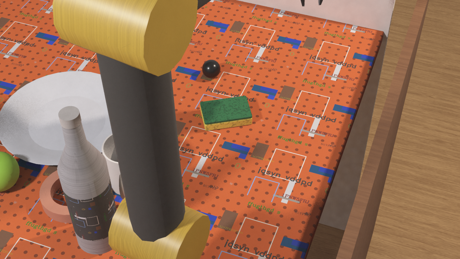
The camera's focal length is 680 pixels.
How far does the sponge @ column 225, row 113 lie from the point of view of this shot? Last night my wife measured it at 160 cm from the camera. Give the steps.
Depth = 160.0 cm (from the question)
There's nothing to calculate: the depth is 160.0 cm.
